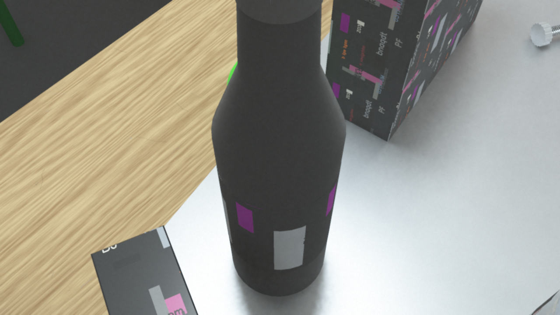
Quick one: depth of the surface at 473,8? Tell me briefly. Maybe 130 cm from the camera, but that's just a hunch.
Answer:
Along the camera's viewing axis, the surface at 473,8 is 44.2 cm out.
